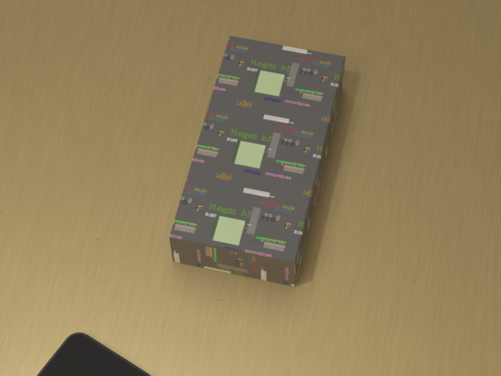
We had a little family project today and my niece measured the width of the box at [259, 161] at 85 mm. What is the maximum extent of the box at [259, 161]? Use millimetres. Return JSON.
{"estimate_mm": 167}

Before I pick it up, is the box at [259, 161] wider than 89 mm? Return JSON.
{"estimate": false}

